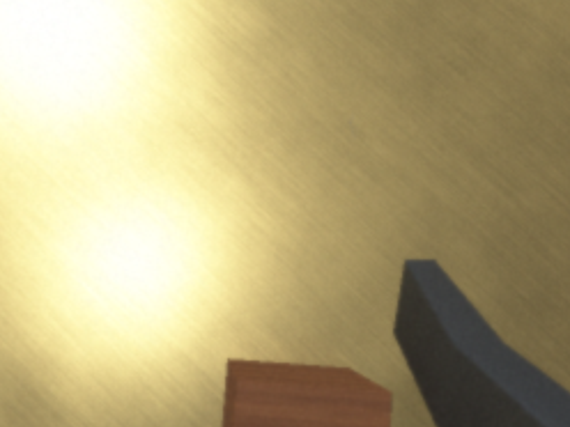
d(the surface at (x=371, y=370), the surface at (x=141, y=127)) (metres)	0.09
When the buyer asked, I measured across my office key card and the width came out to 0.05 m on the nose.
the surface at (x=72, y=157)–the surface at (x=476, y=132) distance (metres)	0.12
